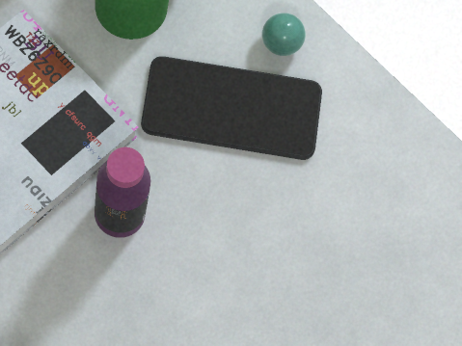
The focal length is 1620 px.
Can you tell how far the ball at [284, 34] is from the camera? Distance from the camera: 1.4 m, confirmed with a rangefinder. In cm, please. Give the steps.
Distance from the camera = 140.0 cm (your figure)
No estimate is needed, so the answer is 140.0 cm.
